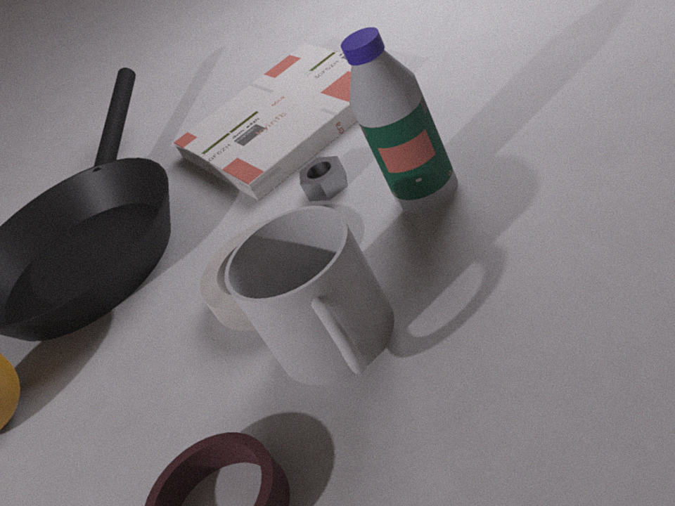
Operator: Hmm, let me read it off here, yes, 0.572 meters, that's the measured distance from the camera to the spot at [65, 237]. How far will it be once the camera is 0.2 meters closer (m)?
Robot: 0.372 meters
